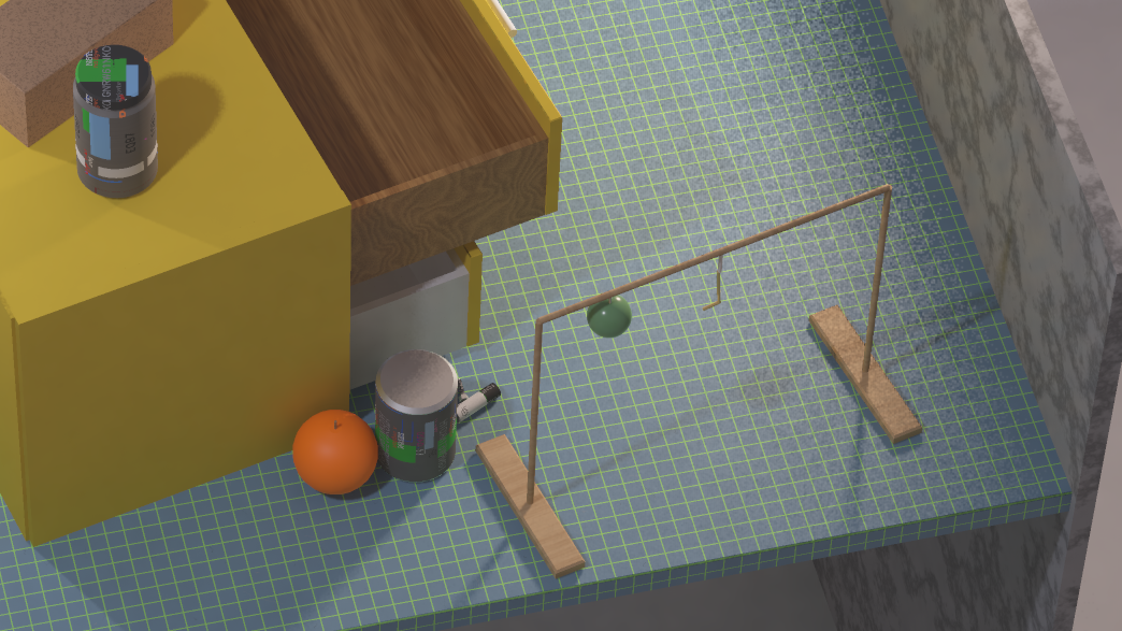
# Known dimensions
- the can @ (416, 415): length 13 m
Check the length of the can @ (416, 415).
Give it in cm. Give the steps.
13 m can't be right, so I'll go by the picture.
Depth ≈ 499.7 cm
Opposite edges: (416, 349), (416, 482)
Span in pixels = 482 − 349 = 133 px
Focal length ≈ 5520 px
Actual span = depth × span in pixels ÷ focal length = 499.7 × 133 ÷ 5520 = 12.0 cm
